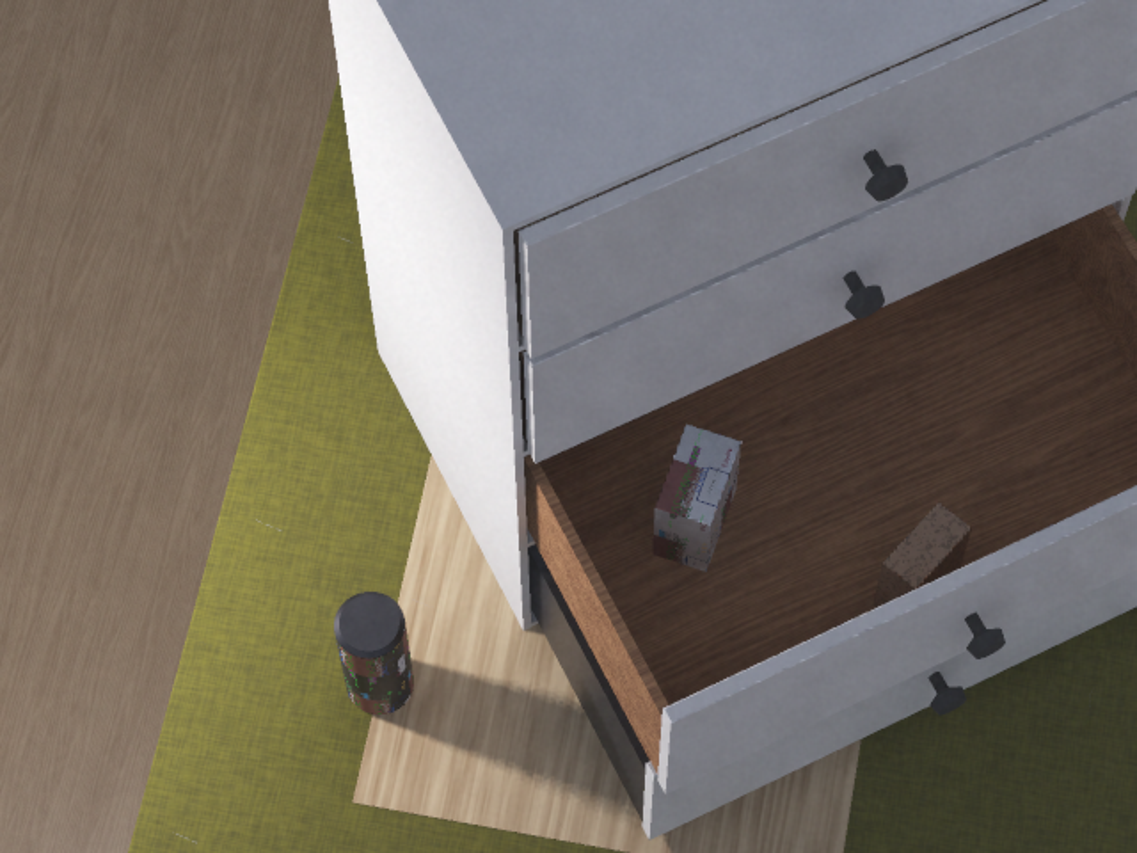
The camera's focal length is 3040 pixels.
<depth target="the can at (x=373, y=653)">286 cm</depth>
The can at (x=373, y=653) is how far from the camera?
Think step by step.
Distance: about 286.0 cm (your figure)
So the depth is 286.0 cm.
